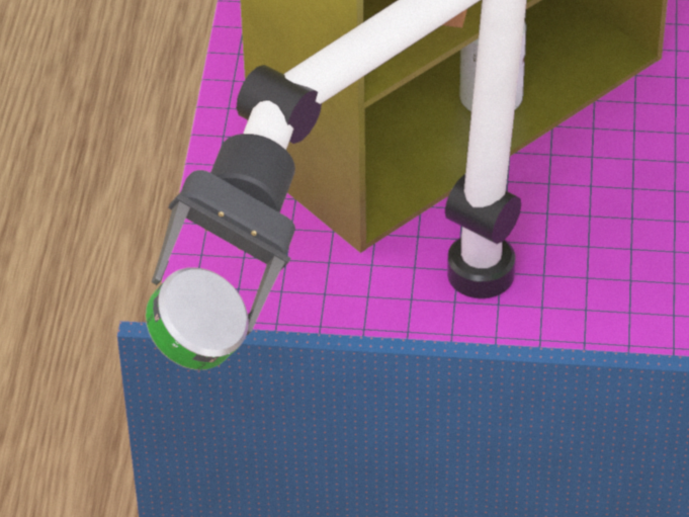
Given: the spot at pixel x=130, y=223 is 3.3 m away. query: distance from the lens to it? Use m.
Depth: 3.3 m.
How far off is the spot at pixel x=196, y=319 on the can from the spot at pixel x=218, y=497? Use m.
It comes to 0.44 m.
